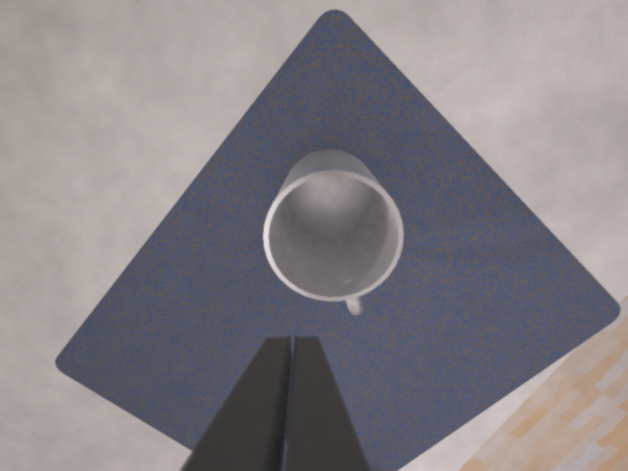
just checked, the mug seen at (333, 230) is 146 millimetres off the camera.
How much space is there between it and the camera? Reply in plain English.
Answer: The depth of the mug seen at (333, 230) is 146 millimetres.
